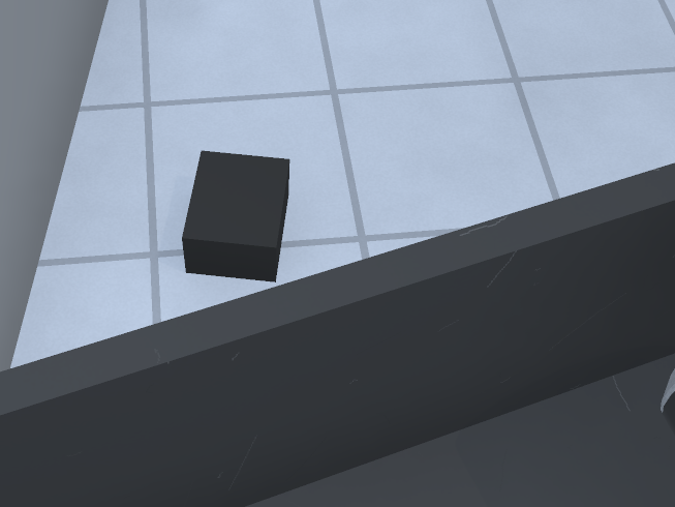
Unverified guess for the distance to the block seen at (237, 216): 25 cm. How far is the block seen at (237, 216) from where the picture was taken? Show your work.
Real span ≈ 2.5 cm
Edges: (188, 210), (284, 220)
Span in the image = sqrt((284 - 188)^2 + (220 - 210)^2) = 97 px
Focal length ≈ 960 px
Distance from the camera = focal length * real span / span in the image = 960 * 2.5 / 97 = 24.7 cm
